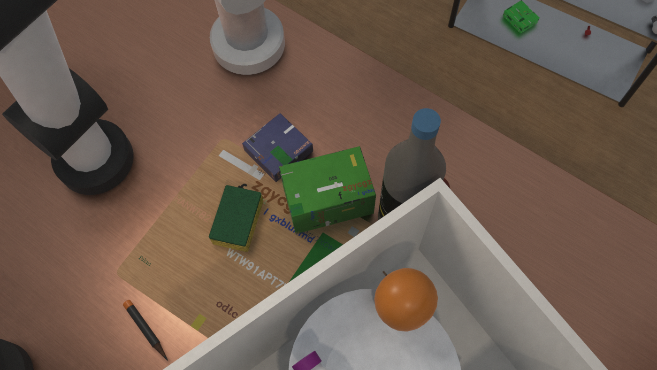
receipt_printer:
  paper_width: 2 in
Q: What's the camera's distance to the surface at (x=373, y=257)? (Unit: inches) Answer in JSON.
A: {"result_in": 31.4}
